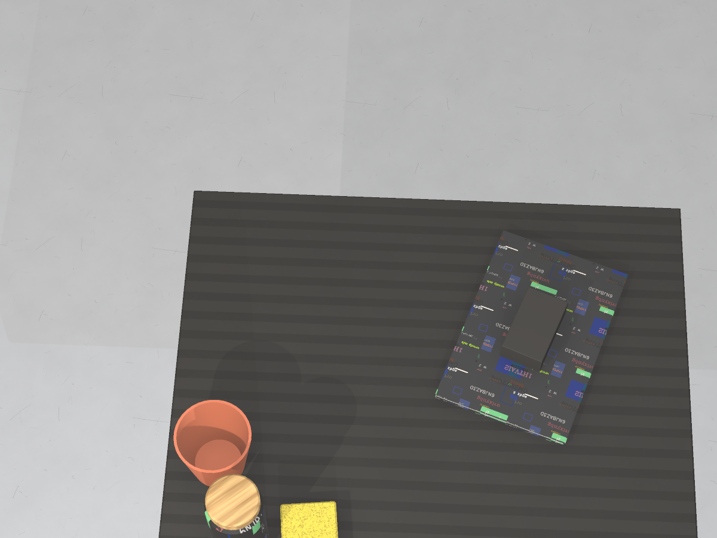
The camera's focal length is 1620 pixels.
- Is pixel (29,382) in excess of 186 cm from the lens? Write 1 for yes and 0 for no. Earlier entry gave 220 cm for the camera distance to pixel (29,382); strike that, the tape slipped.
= 1
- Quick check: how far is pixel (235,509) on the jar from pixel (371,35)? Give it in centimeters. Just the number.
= 143
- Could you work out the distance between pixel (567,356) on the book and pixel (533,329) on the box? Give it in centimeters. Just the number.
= 5
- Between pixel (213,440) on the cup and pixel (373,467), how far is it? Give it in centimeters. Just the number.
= 18
